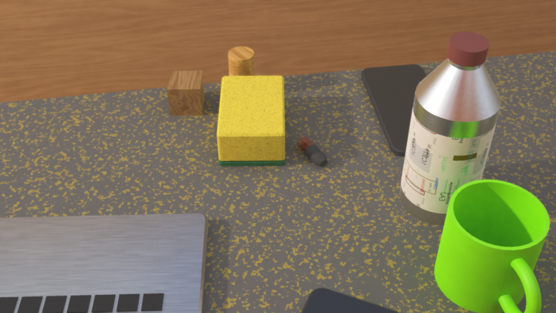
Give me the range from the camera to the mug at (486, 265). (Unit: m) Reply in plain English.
The distance between the lens and the mug at (486, 265) is 0.502 m.

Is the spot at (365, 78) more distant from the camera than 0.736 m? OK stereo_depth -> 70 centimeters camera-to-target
no

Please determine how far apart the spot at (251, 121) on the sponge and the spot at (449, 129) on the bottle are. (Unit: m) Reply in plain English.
The direct distance between the spot at (251, 121) on the sponge and the spot at (449, 129) on the bottle works out to 0.182 m.

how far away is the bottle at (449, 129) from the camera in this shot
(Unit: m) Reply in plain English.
The bottle at (449, 129) is at a depth of 0.492 m.

